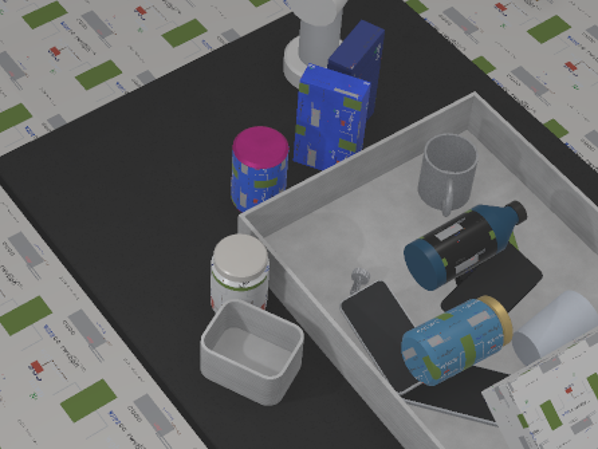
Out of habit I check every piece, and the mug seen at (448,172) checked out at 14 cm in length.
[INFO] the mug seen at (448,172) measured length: 14 cm
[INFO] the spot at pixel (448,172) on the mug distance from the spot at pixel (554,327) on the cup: 35 cm
